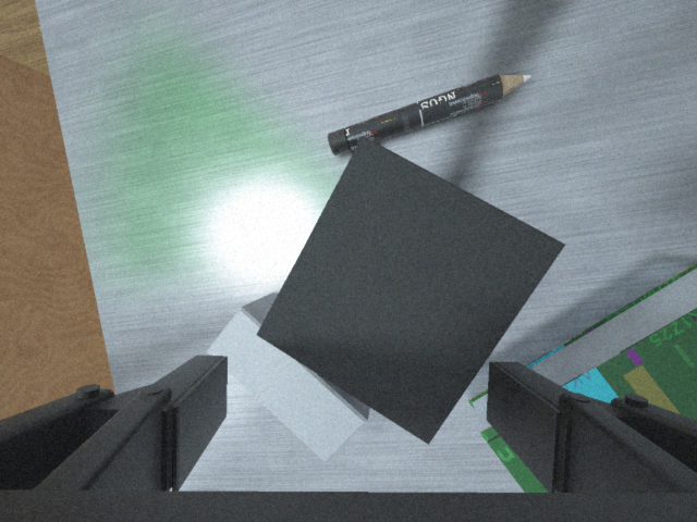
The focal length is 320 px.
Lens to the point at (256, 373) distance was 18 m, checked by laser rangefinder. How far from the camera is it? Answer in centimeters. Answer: Roughly 18 cm. The 18 m figure must have the wrong number or unit.
